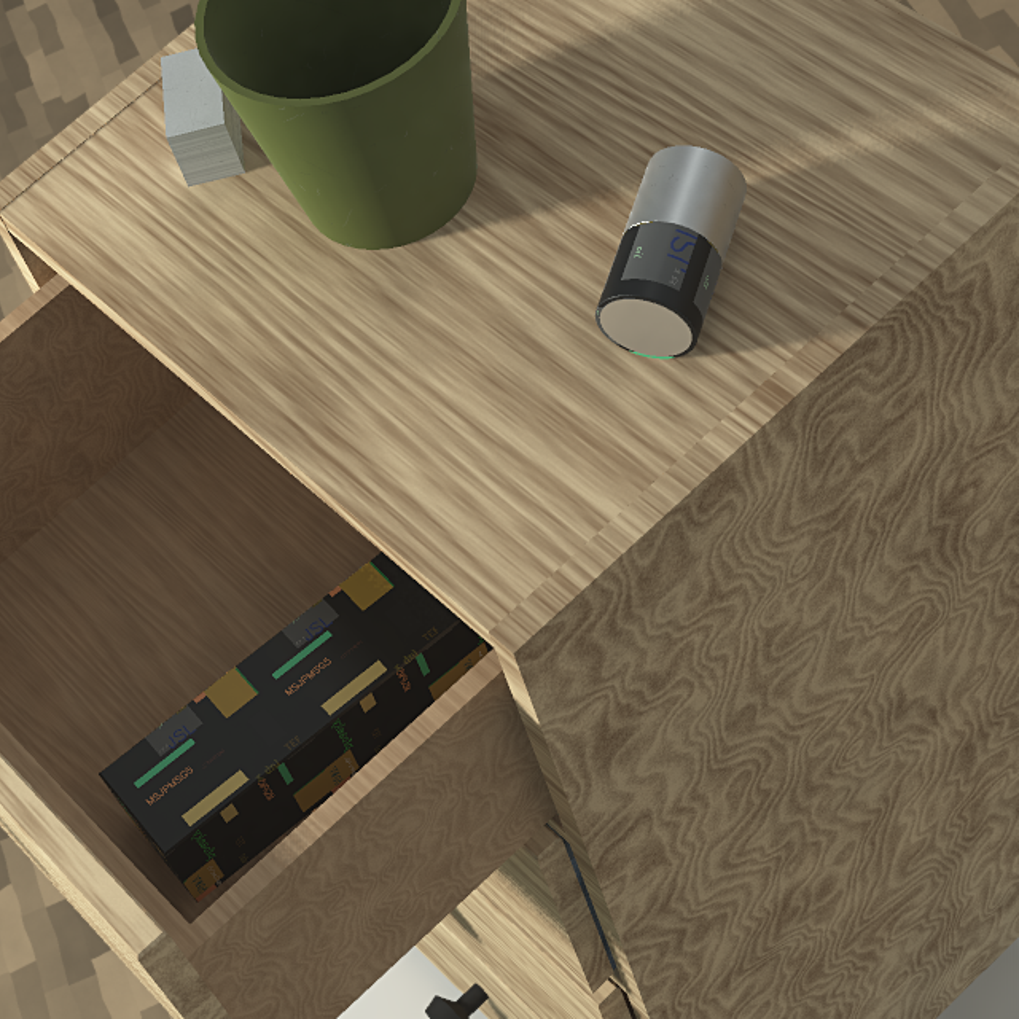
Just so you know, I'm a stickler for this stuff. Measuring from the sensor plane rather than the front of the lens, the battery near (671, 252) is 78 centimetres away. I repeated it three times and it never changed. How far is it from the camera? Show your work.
Distance: about 78.0 cm (your figure)
So the depth is 78.0 cm.
